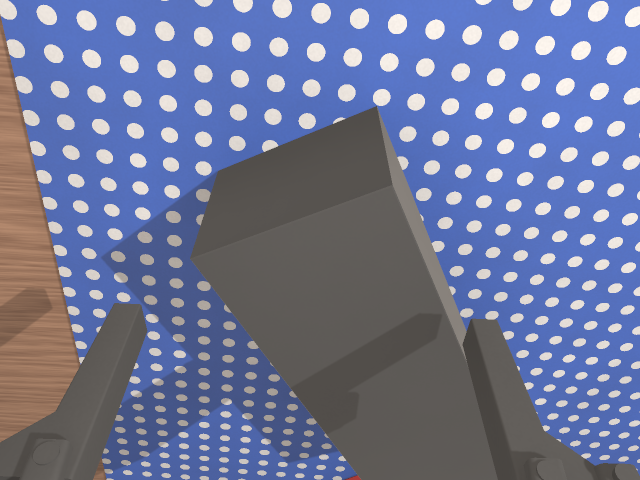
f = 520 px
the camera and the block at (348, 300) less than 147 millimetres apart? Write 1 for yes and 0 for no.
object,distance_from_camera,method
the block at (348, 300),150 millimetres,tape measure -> 0
